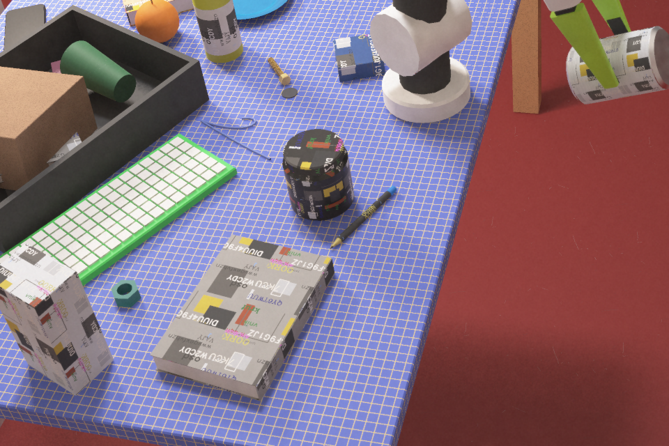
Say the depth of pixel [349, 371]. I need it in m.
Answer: ~1.34 metres
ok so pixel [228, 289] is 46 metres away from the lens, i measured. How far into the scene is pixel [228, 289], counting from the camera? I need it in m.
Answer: Roughly 1.42 metres. The 46 metres figure must have the wrong number or unit.
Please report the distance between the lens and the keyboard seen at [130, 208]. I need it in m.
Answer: ~1.57 metres
